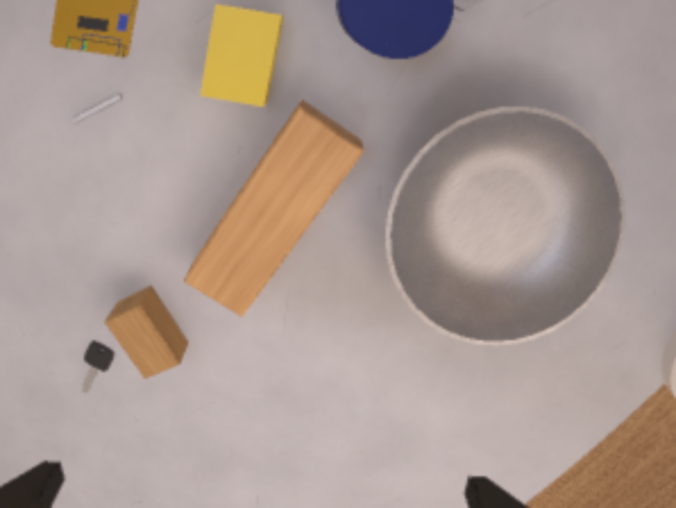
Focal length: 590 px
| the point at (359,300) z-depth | 393 mm |
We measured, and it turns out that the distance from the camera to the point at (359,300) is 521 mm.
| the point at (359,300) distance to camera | 521 mm |
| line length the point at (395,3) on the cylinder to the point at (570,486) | 1795 mm |
